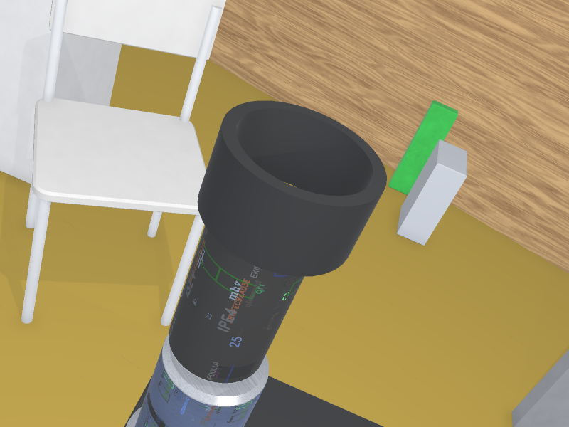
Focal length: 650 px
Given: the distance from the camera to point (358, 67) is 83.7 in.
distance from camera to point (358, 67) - 83.7 in
